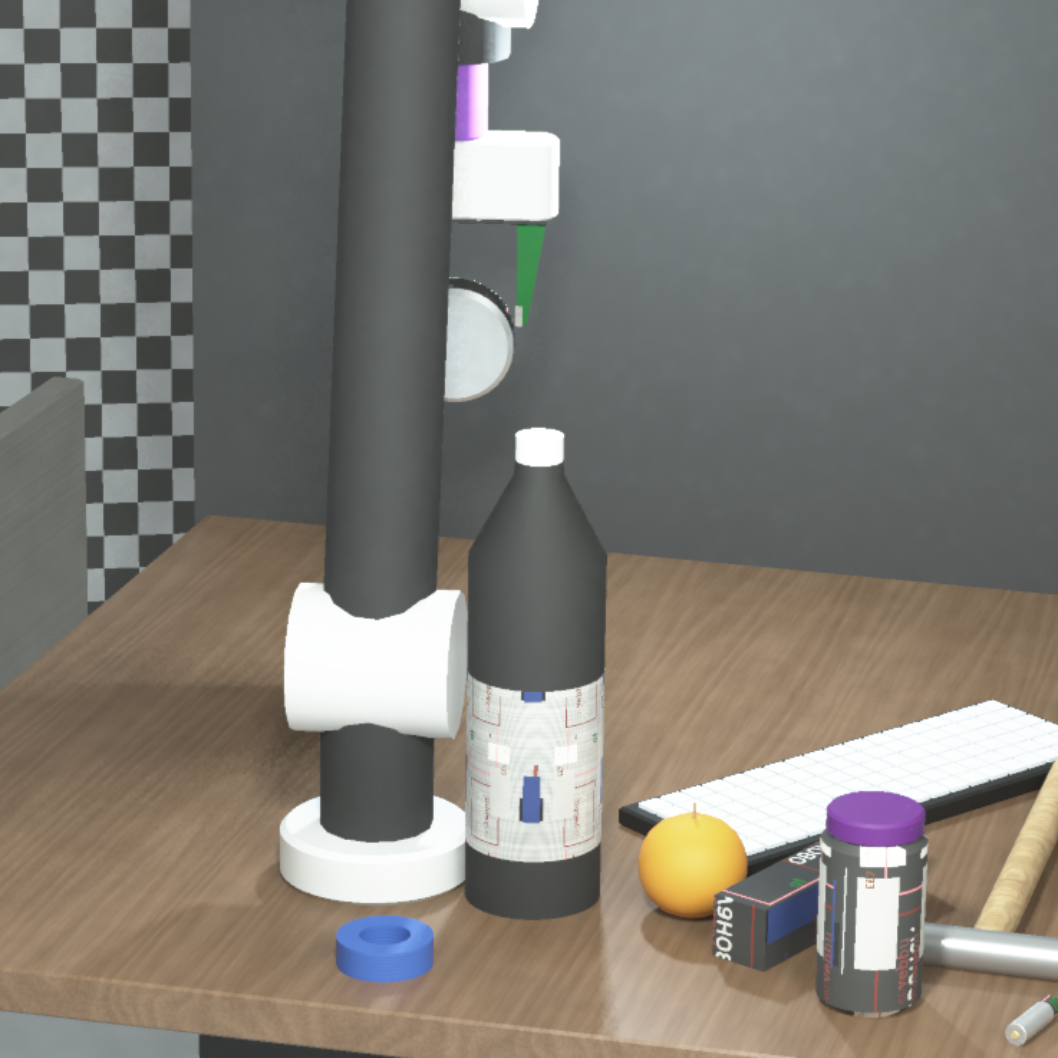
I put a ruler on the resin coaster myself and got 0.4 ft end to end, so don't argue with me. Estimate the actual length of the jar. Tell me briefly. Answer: 0.4 ft, roughly.
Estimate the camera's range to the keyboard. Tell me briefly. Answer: Close to 9.4 ft.
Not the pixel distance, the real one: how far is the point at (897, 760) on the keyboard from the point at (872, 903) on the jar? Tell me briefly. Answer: Just about 1.4 ft.
